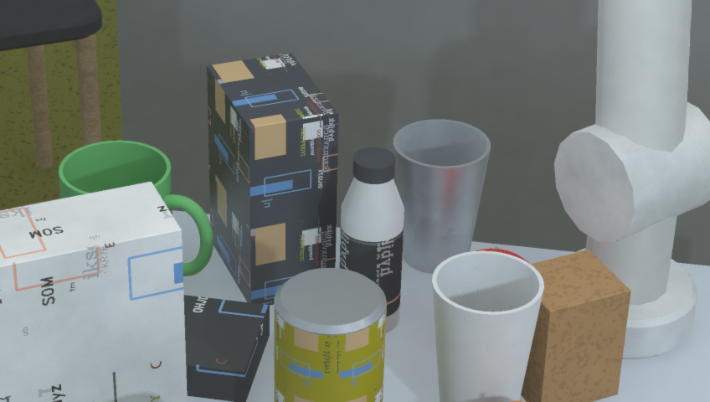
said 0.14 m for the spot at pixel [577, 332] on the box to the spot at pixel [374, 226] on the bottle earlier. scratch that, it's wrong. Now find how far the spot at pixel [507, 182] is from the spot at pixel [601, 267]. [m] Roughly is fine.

0.39

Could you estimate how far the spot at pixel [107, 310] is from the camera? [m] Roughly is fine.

1.08

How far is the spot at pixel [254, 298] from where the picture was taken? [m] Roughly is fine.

1.34

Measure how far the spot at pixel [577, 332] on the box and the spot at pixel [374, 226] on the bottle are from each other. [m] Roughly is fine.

0.16

